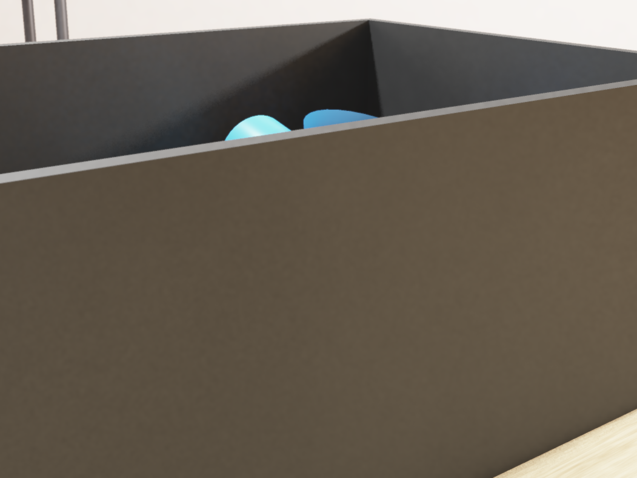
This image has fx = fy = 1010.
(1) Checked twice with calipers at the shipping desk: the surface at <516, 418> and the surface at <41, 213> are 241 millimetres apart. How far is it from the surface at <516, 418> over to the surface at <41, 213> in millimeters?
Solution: Straight line: 241 millimetres.
